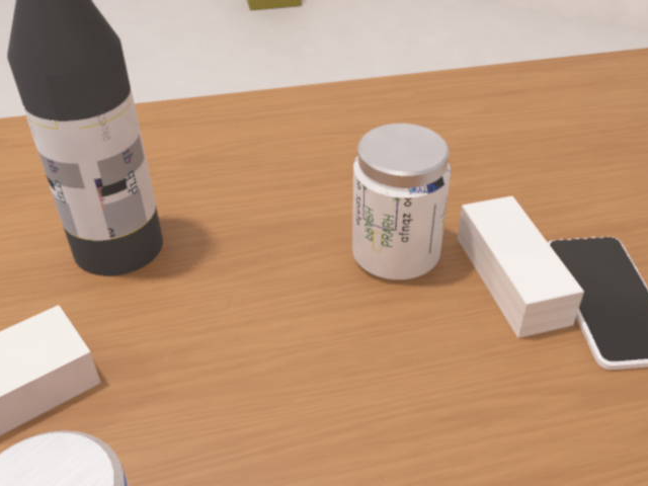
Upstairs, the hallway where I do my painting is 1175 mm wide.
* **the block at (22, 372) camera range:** 492 mm.
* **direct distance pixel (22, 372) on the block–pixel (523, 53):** 2070 mm.
